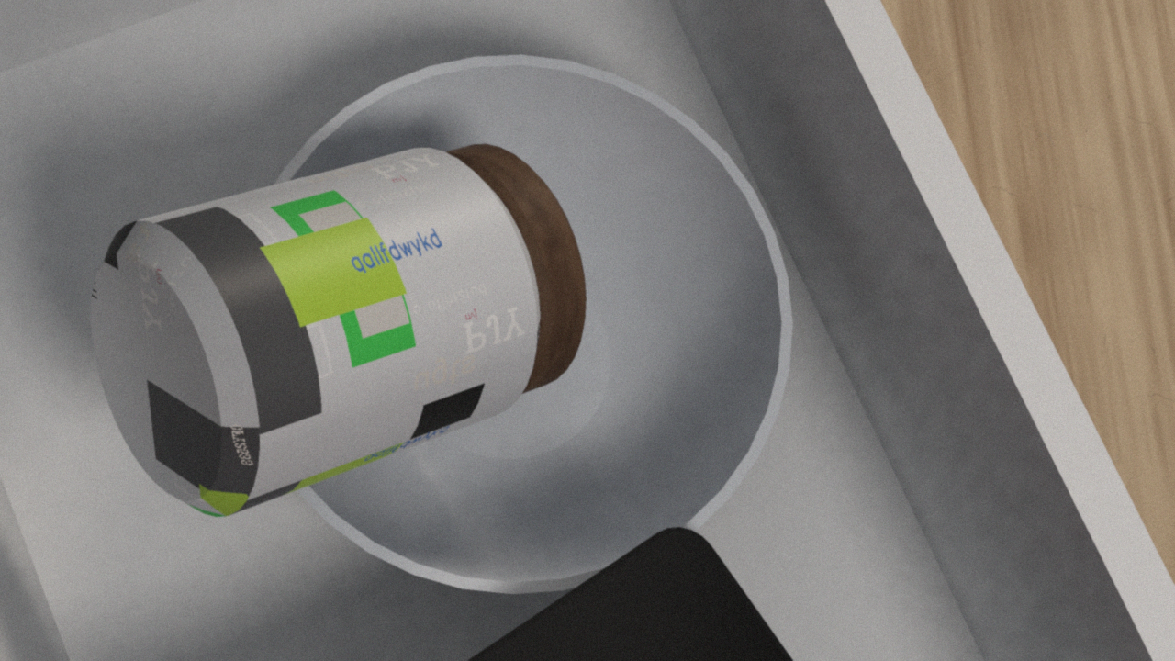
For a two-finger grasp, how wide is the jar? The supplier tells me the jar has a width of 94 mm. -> 94 mm.
